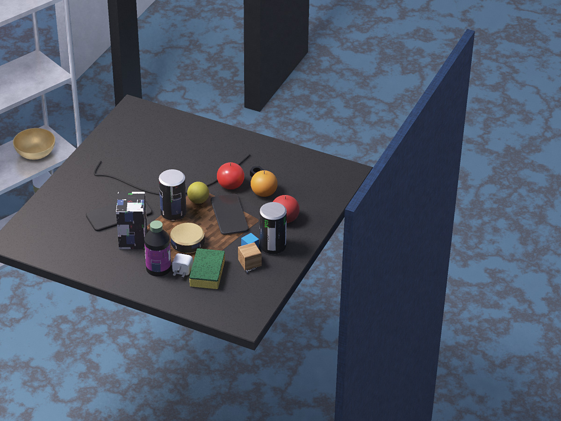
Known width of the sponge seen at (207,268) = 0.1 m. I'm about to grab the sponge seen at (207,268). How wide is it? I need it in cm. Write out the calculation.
True size: about 10.0 cm (given)
Answer: 10.0 cm
